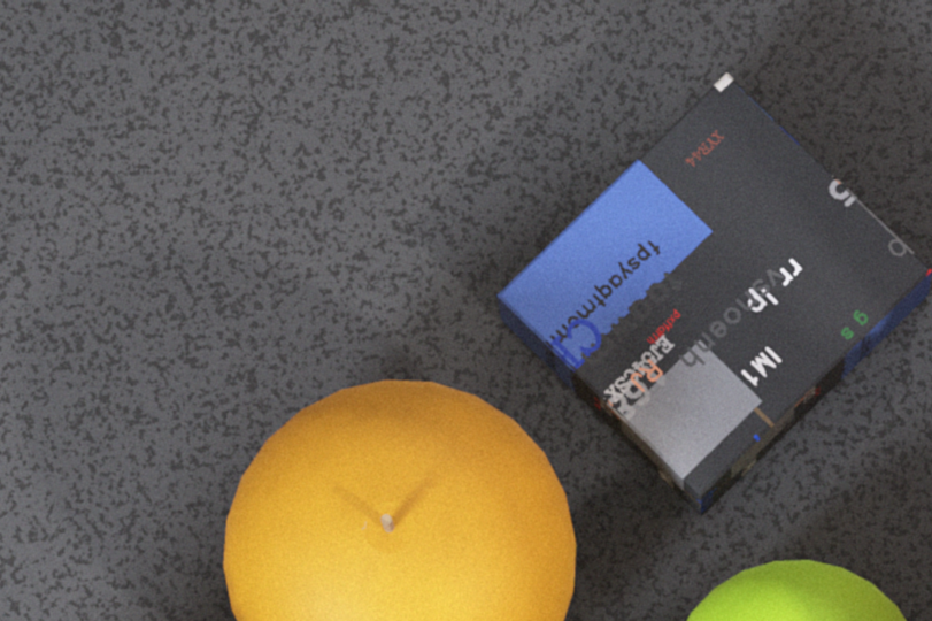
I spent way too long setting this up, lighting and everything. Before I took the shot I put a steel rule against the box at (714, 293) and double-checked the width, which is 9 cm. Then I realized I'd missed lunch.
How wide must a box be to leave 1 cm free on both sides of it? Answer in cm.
It works out to 11 cm.

